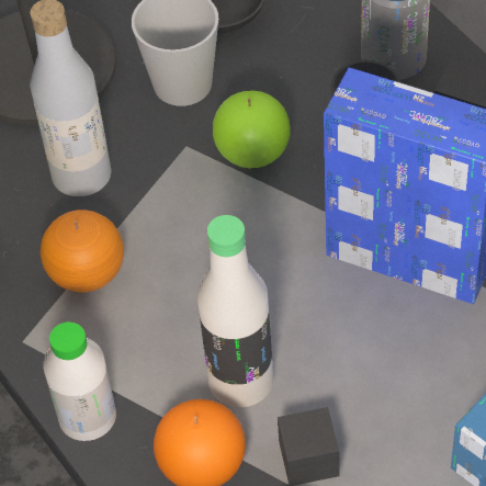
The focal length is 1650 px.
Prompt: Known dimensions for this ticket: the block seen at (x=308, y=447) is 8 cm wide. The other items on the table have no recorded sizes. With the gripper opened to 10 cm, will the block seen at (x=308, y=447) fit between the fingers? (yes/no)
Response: yes

